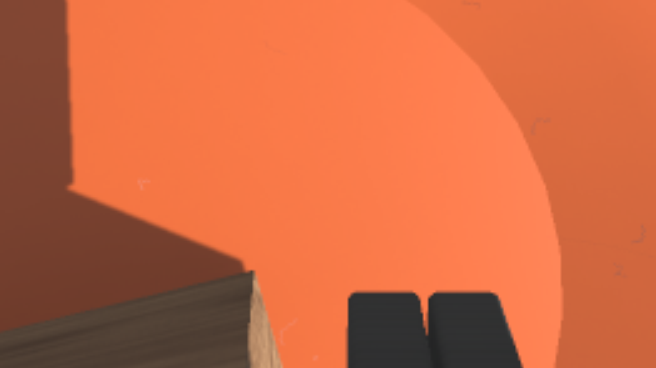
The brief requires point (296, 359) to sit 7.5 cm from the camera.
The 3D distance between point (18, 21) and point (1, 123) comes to 1.4 cm.
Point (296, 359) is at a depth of 16 cm.
